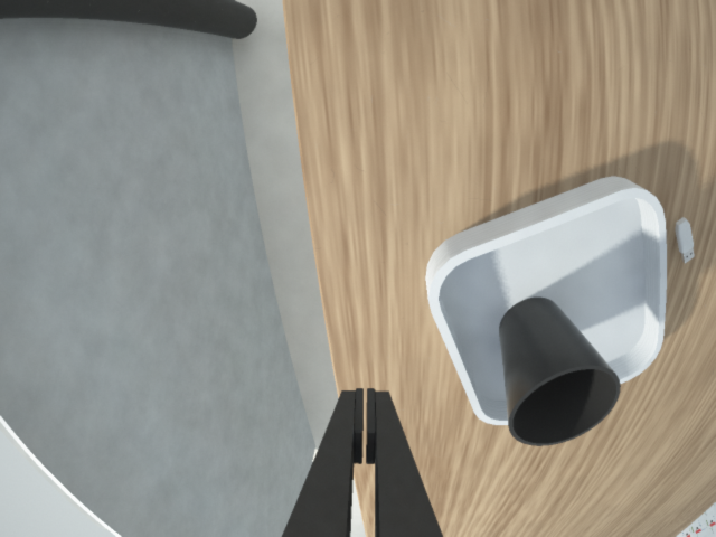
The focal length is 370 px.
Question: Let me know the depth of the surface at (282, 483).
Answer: 102.2 cm

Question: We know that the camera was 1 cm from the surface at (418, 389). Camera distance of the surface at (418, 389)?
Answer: 1 cm can't be right. It looks like about 31.9 cm.

